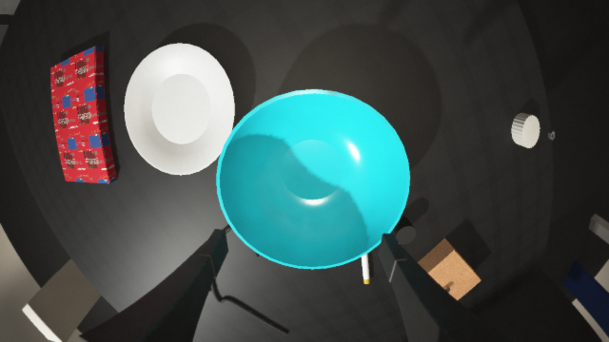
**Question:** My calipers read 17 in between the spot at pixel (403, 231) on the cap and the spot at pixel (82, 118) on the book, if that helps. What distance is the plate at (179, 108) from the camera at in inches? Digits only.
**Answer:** 8.9

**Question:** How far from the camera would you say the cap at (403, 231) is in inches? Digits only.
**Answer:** 9.8

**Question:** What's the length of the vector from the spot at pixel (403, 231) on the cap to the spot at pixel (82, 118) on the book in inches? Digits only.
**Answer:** 17

